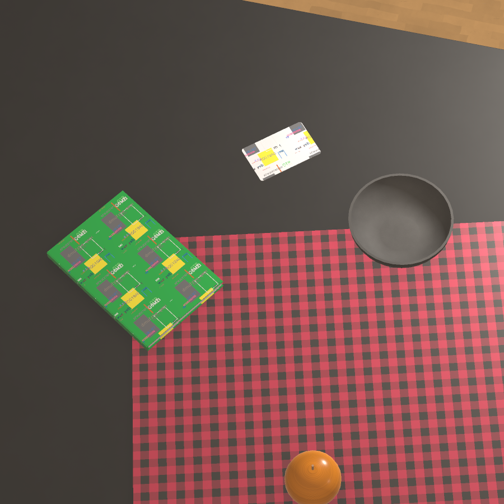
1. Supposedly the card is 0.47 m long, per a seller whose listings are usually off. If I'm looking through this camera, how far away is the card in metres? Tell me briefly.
The card is at a depth of 2.3 m.
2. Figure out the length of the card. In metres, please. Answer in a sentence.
The span of the card along its longest direction is 0.09 m.
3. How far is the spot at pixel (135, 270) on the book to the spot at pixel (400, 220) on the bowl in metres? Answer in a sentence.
A string stretched from the spot at pixel (135, 270) on the book to the spot at pixel (400, 220) on the bowl would measure 0.33 m.
